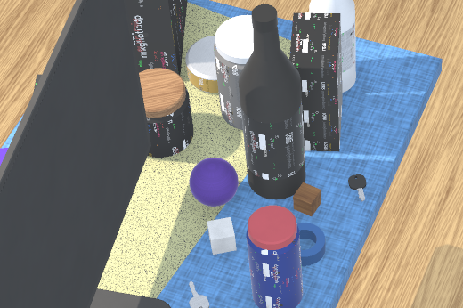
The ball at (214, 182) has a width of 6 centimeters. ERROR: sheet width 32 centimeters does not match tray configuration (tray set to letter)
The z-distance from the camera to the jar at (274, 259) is 175 centimeters.
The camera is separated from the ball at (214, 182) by 191 centimeters.
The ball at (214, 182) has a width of 6 centimeters.
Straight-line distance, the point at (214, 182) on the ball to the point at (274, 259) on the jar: 19 centimeters.
